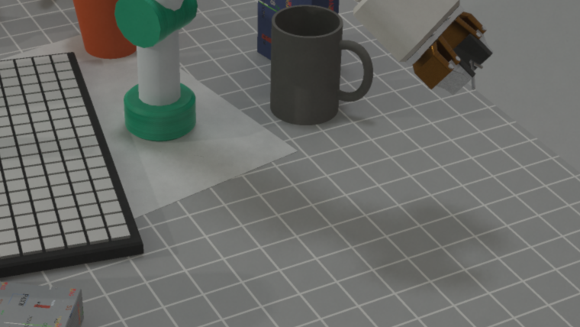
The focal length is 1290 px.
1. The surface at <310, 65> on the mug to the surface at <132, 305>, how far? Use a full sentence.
The Euclidean distance from the surface at <310, 65> on the mug to the surface at <132, 305> measures 13.2 in.
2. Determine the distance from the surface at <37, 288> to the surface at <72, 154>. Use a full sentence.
The Euclidean distance from the surface at <37, 288> to the surface at <72, 154> measures 8.6 in.
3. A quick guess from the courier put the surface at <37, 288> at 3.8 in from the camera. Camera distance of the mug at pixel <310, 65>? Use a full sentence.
The range from the camera to the mug at pixel <310, 65> is 50.7 in.
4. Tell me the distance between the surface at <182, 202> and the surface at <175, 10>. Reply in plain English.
Straight-line distance, the surface at <182, 202> to the surface at <175, 10>: 7.2 in.
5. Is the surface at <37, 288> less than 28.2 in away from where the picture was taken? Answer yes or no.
No
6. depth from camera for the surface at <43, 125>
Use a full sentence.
The camera sees the surface at <43, 125> at a depth of 50.4 in.
